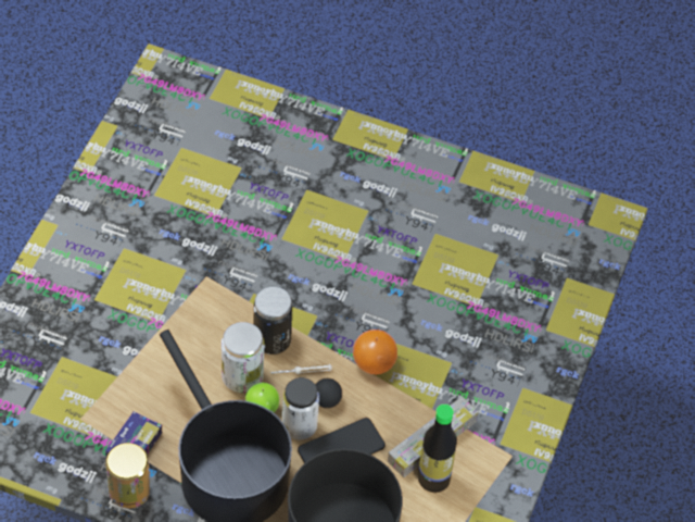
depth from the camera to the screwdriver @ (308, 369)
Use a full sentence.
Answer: The range from the camera to the screwdriver @ (308, 369) is 3.8 m.
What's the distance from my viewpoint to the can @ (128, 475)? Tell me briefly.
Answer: Measured from the camera, the can @ (128, 475) is 3.54 m away.
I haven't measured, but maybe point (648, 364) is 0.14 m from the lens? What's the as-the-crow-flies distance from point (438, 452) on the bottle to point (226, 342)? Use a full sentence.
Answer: As the crow flies, point (438, 452) on the bottle to point (226, 342) is 0.44 m.
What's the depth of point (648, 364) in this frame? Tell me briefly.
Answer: The depth of point (648, 364) is 4.75 m.
